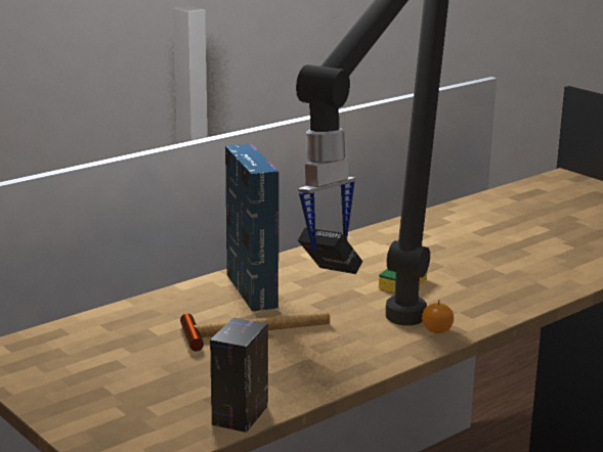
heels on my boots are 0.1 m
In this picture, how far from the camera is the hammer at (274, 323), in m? 2.18 m
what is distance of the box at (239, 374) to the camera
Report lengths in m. 1.82 m
